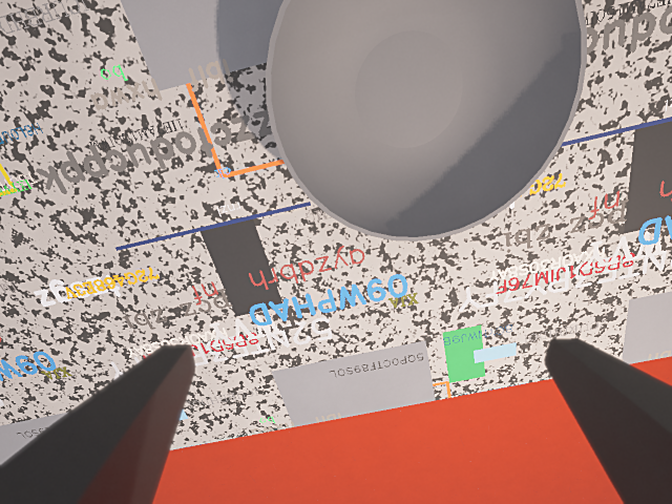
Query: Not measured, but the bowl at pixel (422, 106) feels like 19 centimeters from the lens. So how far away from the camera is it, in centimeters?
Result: 25.6 centimeters
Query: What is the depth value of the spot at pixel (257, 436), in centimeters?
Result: 126.4 centimeters
